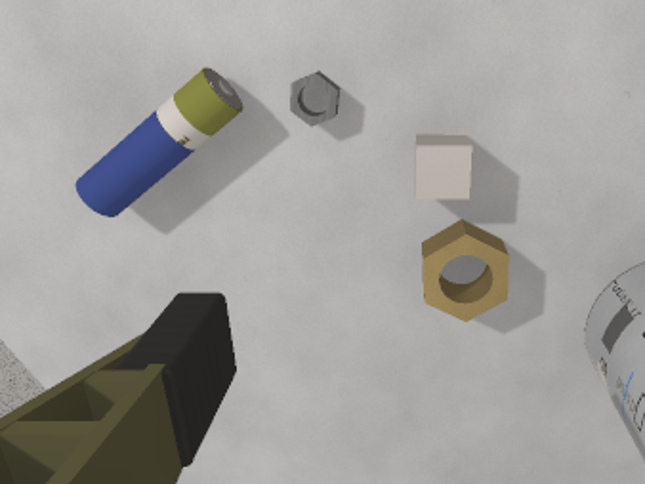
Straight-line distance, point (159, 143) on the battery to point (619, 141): 0.165 m.
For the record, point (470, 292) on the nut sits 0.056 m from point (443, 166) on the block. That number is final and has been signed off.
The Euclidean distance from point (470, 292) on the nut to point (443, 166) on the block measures 0.056 m.
